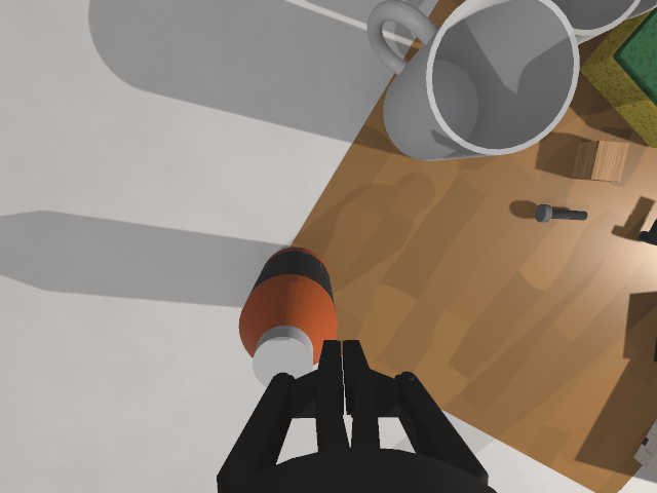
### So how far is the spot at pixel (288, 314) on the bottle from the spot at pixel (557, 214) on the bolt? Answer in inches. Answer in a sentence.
Measured point to point, the spot at pixel (288, 314) on the bottle and the spot at pixel (557, 214) on the bolt are 9.8 in apart.

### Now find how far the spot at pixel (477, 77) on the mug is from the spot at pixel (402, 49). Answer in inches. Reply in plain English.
Straight-line distance, the spot at pixel (477, 77) on the mug to the spot at pixel (402, 49): 2.4 in.

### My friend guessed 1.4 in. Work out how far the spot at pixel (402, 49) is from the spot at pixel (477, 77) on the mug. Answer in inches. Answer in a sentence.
The Euclidean distance from the spot at pixel (477, 77) on the mug to the spot at pixel (402, 49) measures 2.4 in.

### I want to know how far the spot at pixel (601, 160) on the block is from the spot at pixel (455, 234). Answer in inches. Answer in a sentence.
The straight-line distance between the spot at pixel (601, 160) on the block and the spot at pixel (455, 234) is 4.8 in.

